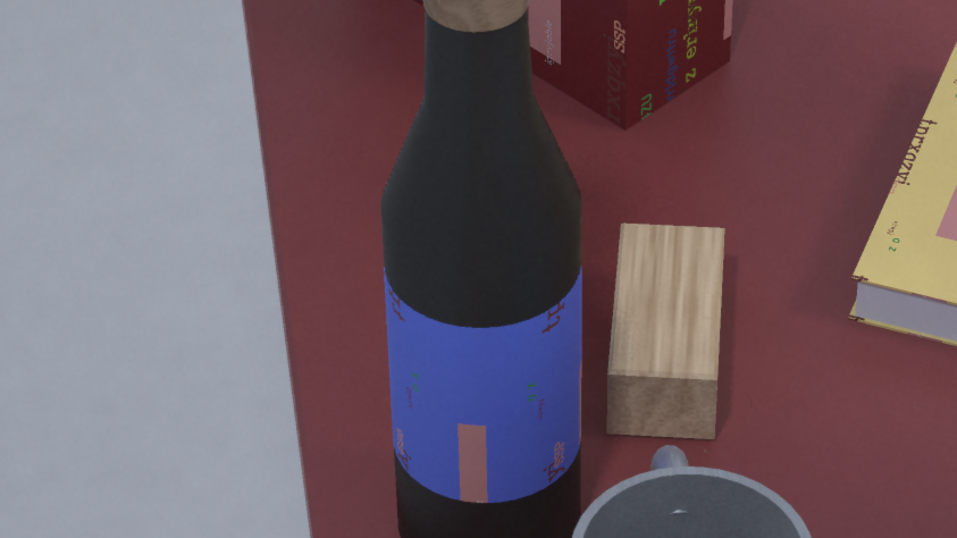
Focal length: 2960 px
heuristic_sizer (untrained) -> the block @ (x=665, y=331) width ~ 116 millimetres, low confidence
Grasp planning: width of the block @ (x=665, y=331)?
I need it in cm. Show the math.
Depth ≈ 99.5 cm
Opposite edges: (612, 328), (718, 333)
Span in pixels = sqrt((718 - 612)^2 + (333 - 328)^2) = 106 px
Real span = depth * span in pixels / focal length = 99.5 * 106 / 2960 = 3.6 cm
